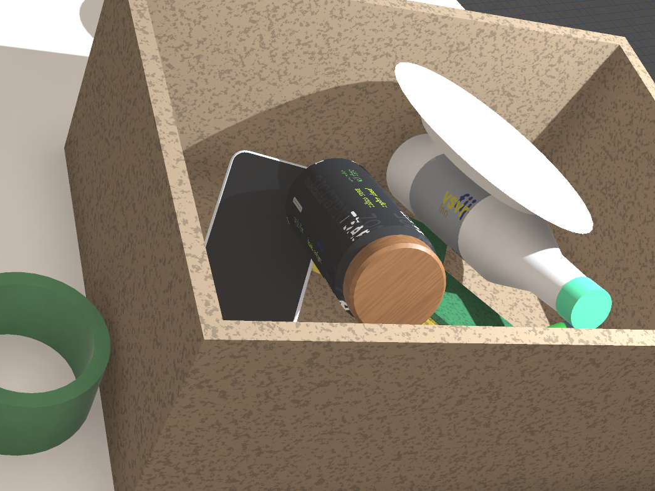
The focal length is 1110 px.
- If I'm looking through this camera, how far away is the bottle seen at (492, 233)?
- The camera is 29.2 in from the bottle seen at (492, 233).
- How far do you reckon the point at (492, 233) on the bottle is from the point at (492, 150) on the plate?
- Just about 2.9 in.
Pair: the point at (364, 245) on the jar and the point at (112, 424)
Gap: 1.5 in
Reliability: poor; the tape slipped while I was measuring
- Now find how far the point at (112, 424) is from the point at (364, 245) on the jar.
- I get 7.2 in.
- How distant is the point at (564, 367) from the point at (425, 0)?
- Just about 24.1 in.
